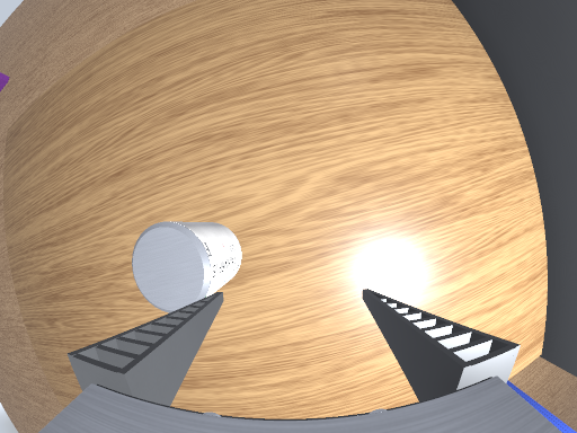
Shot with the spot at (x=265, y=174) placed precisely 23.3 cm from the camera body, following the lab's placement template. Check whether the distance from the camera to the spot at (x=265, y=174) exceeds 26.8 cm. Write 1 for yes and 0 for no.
0
